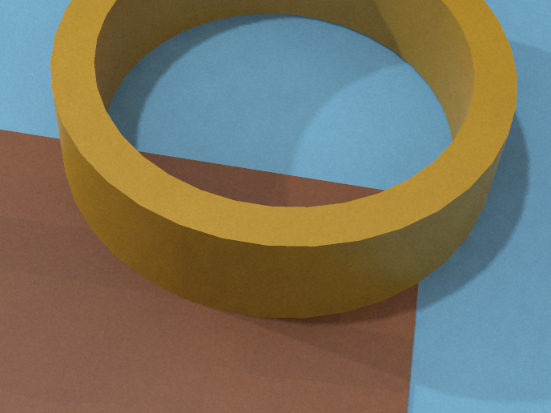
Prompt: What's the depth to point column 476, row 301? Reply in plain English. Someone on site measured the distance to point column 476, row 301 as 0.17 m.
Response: It's 0.17 m away.

